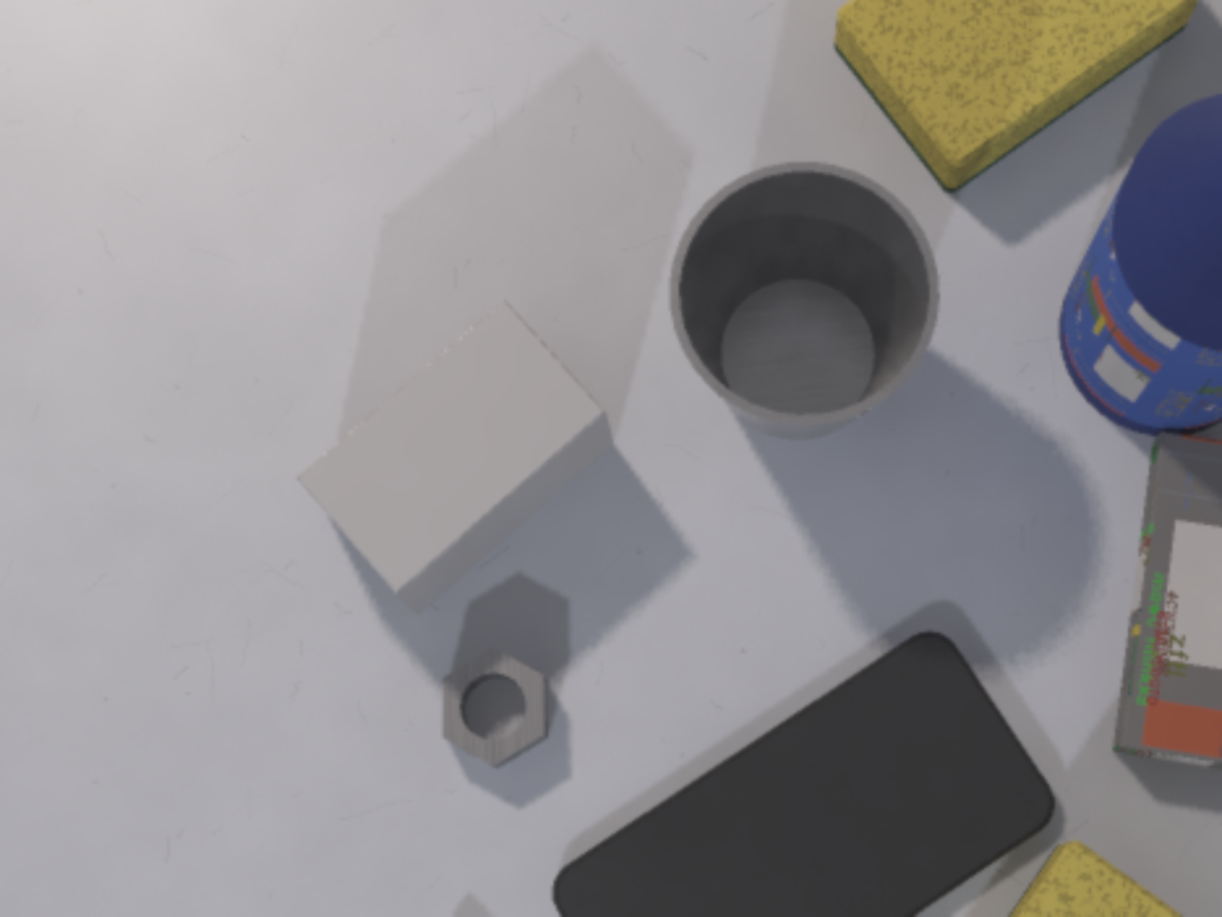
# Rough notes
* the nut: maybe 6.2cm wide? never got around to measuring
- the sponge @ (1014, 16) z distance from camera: 89cm
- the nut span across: 3.3cm
